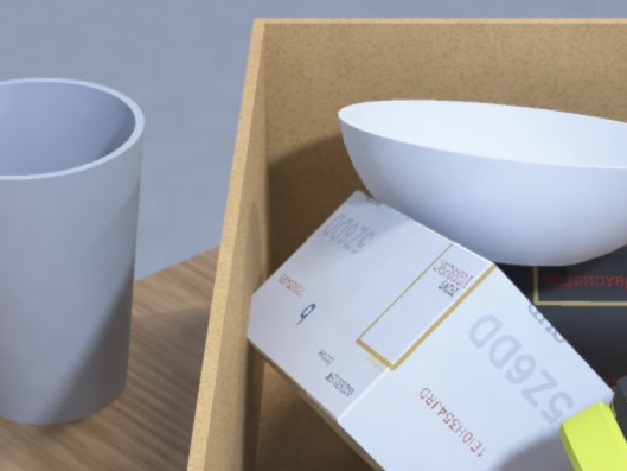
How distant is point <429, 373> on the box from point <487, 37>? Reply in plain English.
It comes to 224 mm.
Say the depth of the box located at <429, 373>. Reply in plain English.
Approximately 667 mm.
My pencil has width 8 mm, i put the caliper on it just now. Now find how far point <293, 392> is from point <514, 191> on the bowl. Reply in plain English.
Somewhere around 157 mm.
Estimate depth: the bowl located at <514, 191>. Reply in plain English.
Roughly 731 mm.
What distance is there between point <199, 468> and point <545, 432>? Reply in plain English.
Looks like 127 mm.
